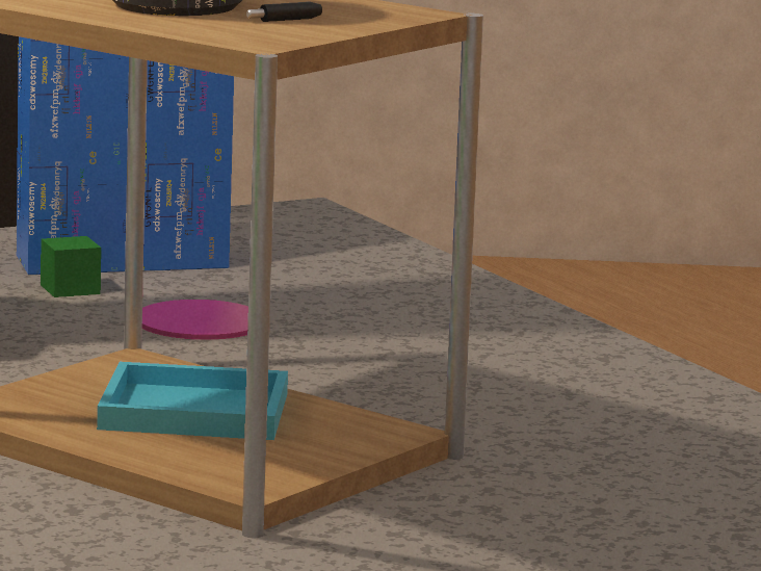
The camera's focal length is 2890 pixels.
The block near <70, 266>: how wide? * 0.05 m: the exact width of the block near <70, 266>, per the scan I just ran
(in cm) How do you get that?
True span = 5.0 cm, as given
So the width is 5.0 cm.
